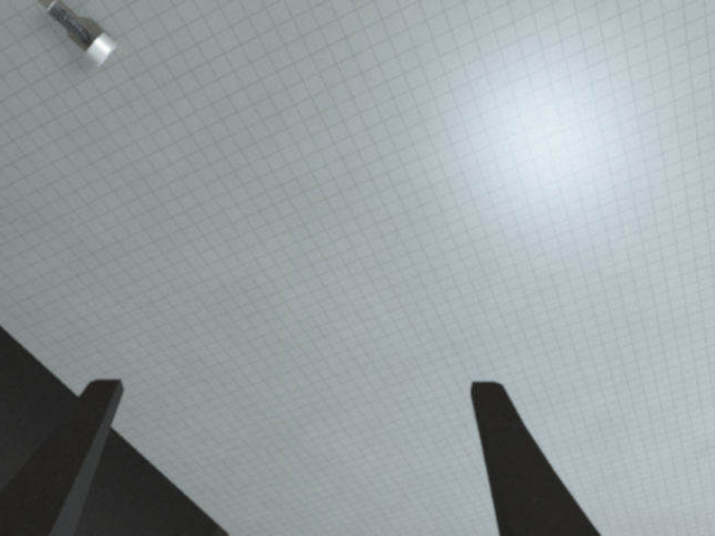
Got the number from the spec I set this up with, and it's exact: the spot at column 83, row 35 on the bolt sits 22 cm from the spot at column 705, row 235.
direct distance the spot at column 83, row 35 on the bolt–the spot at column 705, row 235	22 cm
